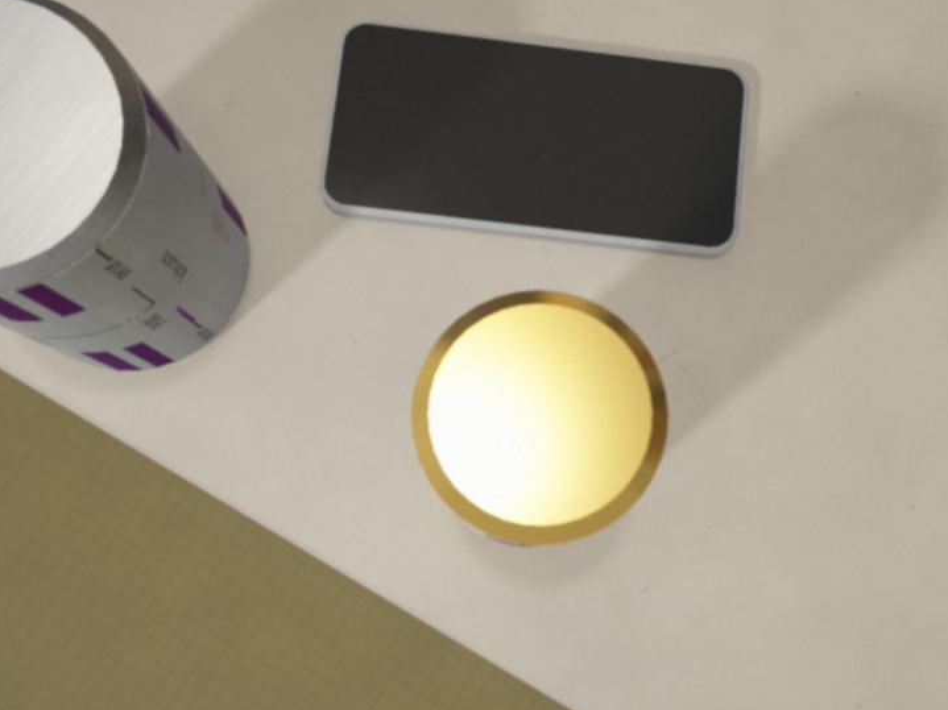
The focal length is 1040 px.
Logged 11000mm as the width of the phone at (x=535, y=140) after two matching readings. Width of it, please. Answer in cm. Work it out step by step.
11000mm can't be right, so I'll go by the picture.
Depth: about 35.1 cm
Edges: (524, 236), (548, 44)
Apparent size = sqrt((548 - 524)^2 + (236 - 44)^2) = 193 px
Real size = depth * apparent size / focal length = 35.1 * 193 / 1040 = 6.5 cm
